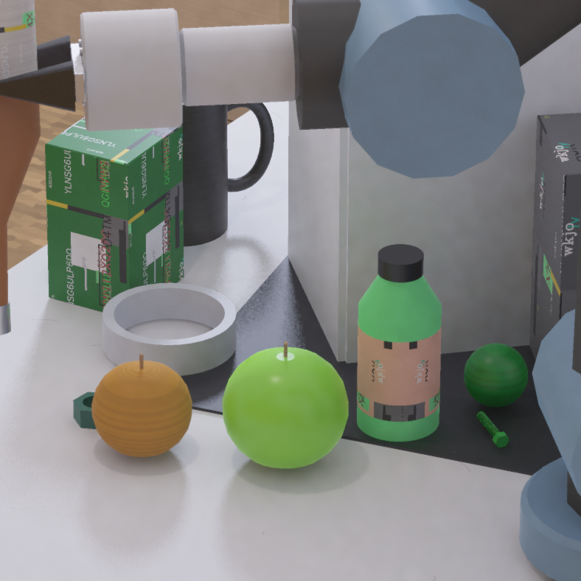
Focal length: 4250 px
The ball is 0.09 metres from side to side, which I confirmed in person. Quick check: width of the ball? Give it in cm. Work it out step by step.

Real span ≈ 9.0 cm (given)
Answer: 9.0 cm
